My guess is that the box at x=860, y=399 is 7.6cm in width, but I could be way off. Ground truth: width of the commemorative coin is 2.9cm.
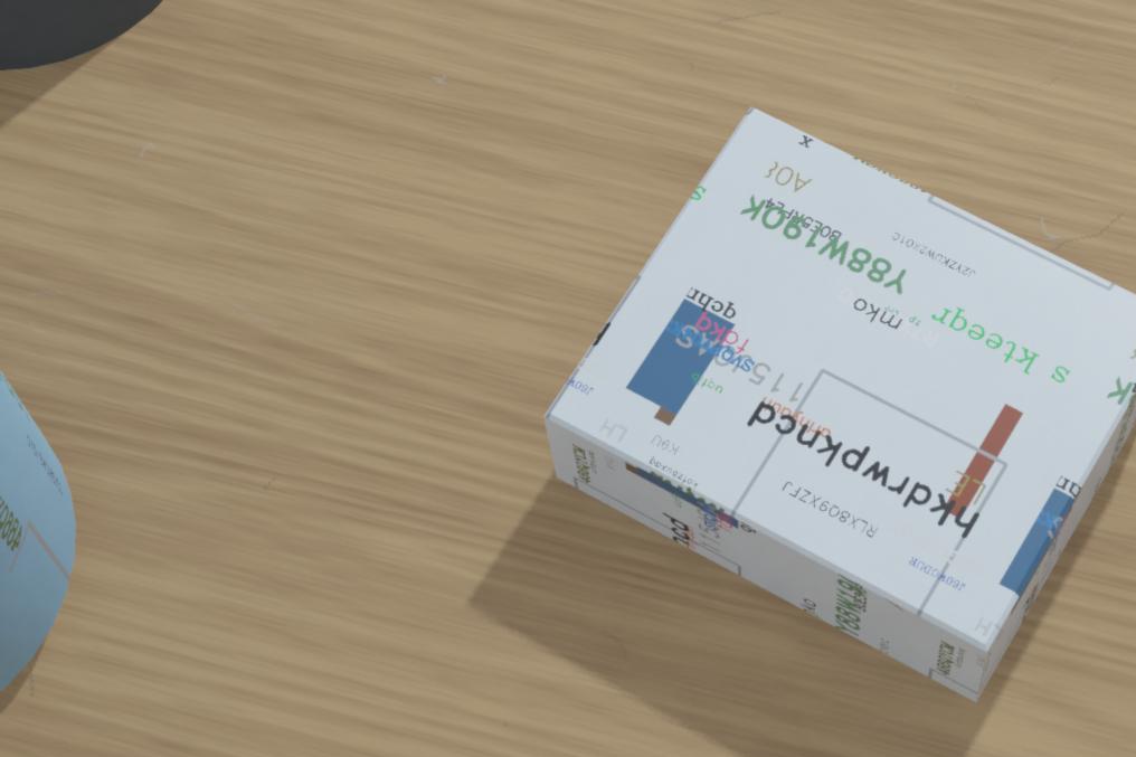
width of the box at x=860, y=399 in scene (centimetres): 8.7
